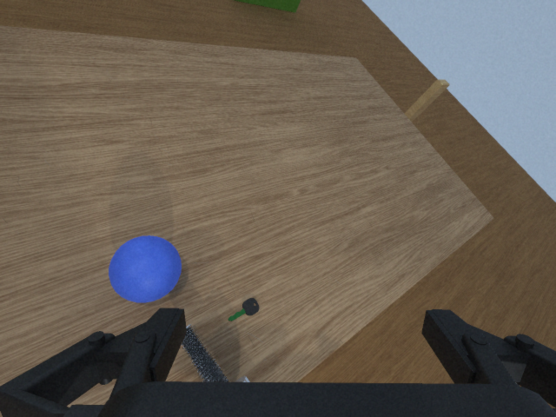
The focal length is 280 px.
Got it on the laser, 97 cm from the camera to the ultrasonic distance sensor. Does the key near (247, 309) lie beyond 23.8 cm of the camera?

Yes

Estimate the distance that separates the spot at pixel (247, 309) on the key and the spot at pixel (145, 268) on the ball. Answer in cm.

Around 13.4 cm

